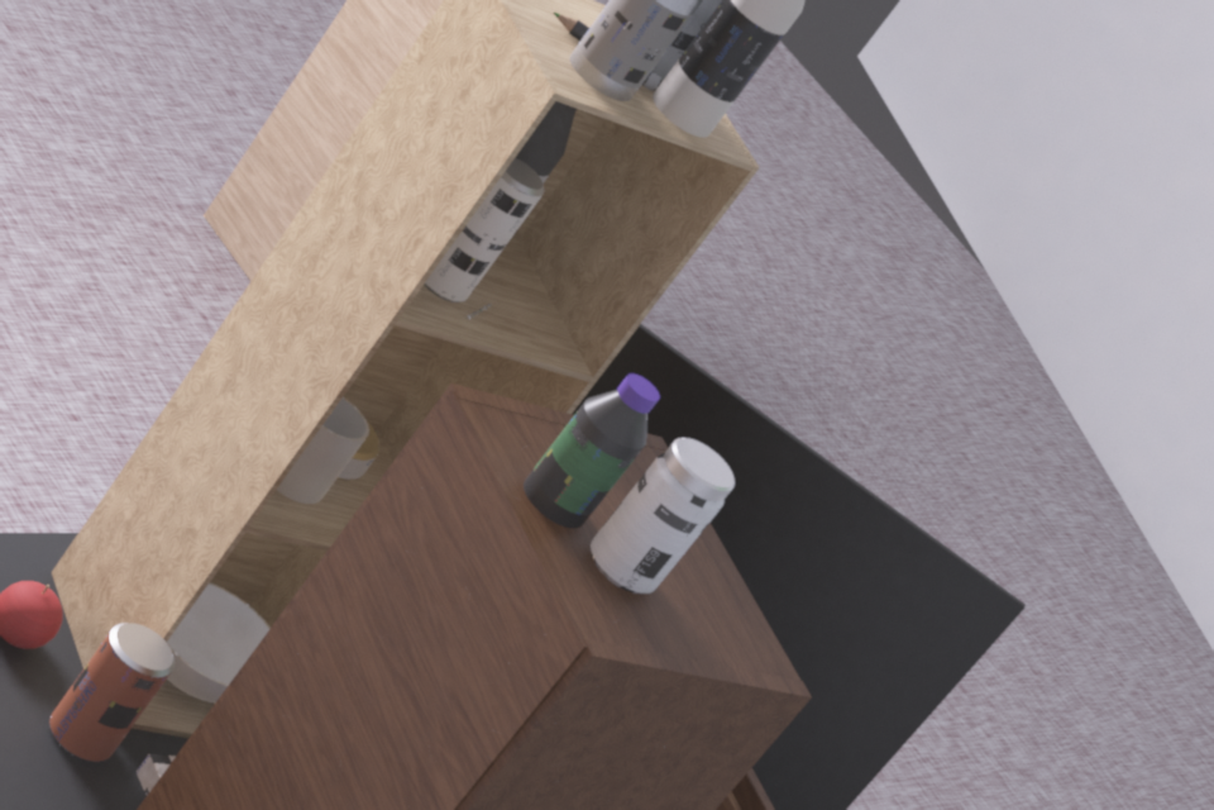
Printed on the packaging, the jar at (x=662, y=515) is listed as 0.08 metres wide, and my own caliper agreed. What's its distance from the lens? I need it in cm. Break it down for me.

Physical size ≈ 8.0 cm (as stated)
Endpoints: (631, 491), (693, 541)
Size in pixels = √((693 − 631)² + (541 − 491)²) = 80 px
Focal length ≈ 3040 px
Depth = focal length × physical size / size in pixels = 3040 × 8.0 / 80 = 304.0 cm
